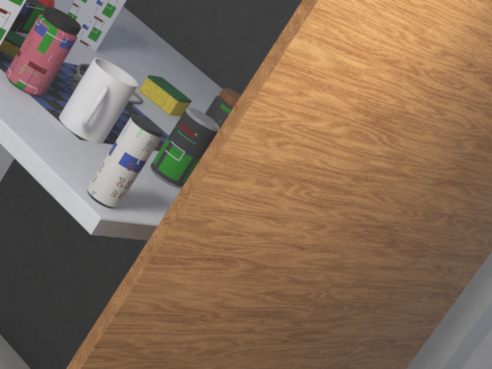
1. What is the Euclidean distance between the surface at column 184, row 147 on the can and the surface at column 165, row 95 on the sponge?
Around 1.5 ft, point to point.
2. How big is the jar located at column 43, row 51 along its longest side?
It's about 0.5 ft long.
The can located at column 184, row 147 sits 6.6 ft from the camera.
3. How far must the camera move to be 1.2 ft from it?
That would be 5.4 ft.
